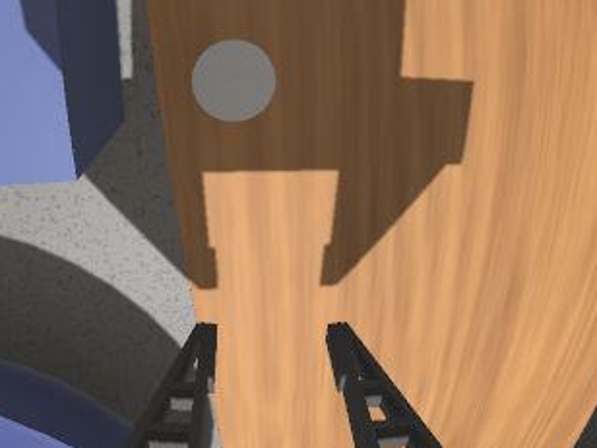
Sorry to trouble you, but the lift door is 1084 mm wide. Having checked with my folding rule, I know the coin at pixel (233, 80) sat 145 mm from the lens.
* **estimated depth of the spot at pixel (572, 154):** 182 mm
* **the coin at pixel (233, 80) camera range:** 145 mm
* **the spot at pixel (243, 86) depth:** 146 mm
